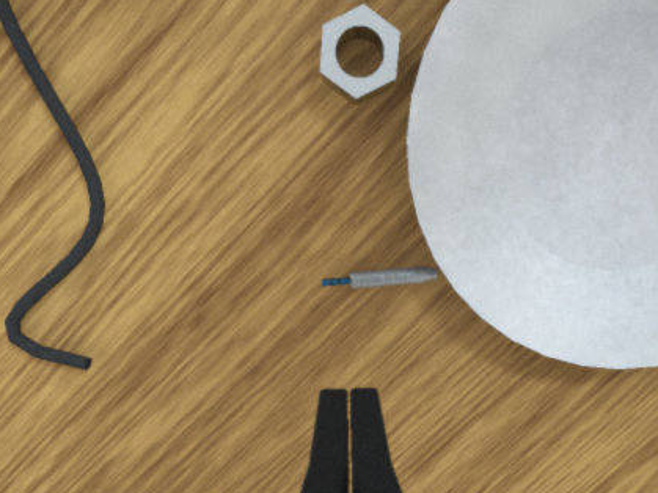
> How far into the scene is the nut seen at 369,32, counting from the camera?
8.3 inches
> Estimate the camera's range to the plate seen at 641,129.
8.5 inches
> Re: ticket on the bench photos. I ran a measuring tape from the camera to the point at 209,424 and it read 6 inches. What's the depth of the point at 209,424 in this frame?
6 inches
